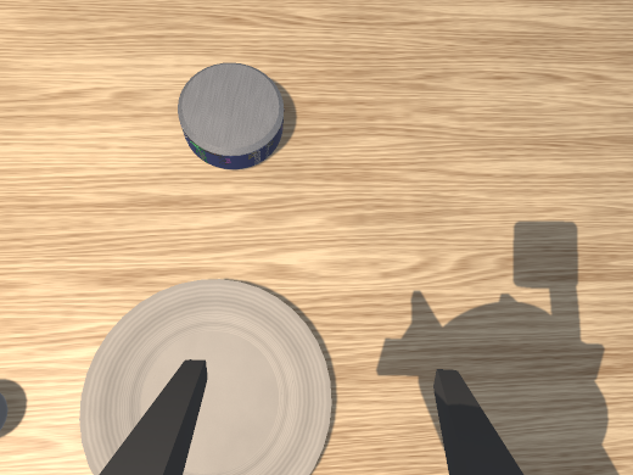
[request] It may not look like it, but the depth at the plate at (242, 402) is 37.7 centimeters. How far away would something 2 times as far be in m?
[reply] 0.754 metres
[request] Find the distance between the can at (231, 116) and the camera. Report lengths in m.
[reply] roughly 0.409 metres
